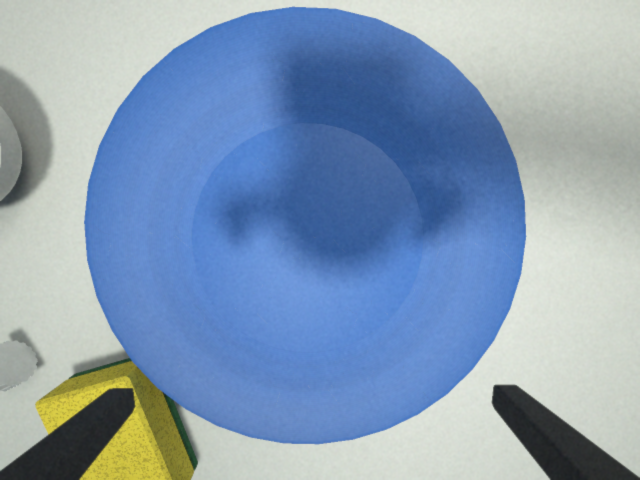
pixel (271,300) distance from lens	195 millimeters
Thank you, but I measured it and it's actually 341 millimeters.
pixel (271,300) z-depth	341 millimeters
